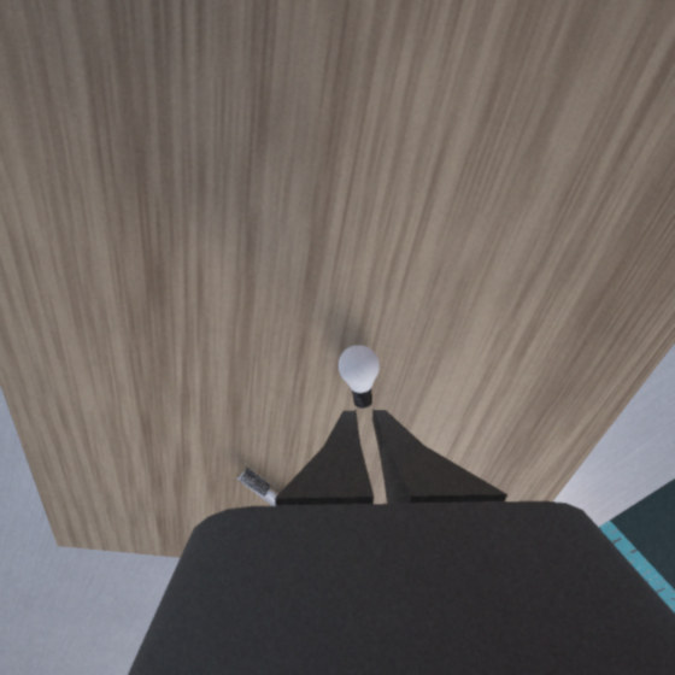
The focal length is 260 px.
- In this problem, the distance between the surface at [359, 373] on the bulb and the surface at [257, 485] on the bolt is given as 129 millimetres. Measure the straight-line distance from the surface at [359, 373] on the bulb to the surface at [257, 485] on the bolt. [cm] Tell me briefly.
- Straight line: 12.9 cm.
